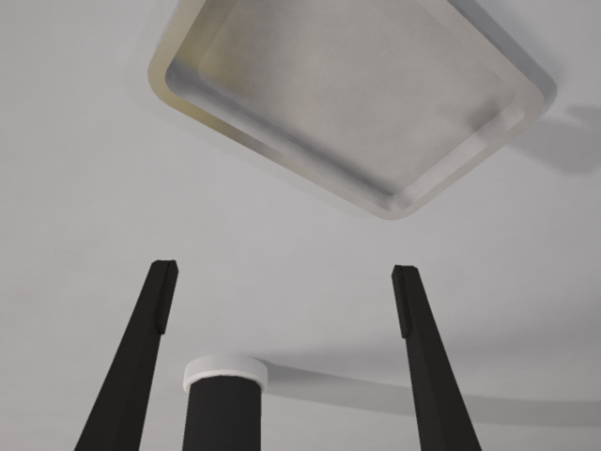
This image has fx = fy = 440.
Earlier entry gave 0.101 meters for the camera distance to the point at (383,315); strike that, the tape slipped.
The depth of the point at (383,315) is 0.406 meters.
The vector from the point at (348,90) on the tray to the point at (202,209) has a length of 0.125 meters.
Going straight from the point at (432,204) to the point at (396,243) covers 0.045 meters.
